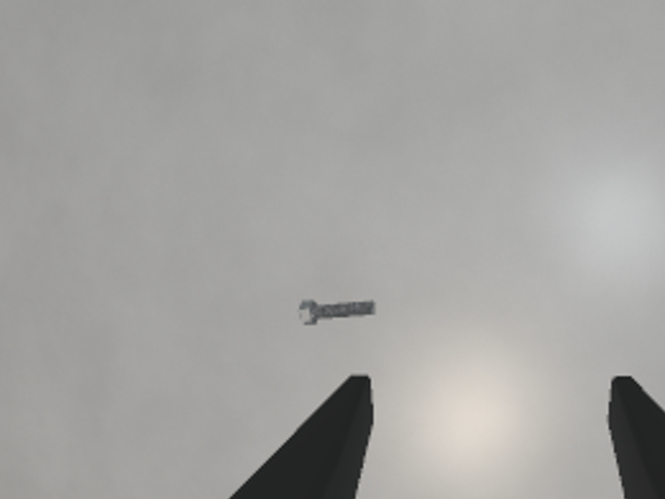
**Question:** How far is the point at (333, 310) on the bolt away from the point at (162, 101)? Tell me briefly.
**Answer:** Straight line: 12.4 centimeters.

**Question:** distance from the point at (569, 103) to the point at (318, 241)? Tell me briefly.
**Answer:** roughly 11.7 centimeters

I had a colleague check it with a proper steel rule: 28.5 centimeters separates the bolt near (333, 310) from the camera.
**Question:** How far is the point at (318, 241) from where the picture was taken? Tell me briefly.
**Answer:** Depth: 29.1 centimeters.

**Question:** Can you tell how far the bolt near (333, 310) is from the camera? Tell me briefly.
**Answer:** 28.5 centimeters.

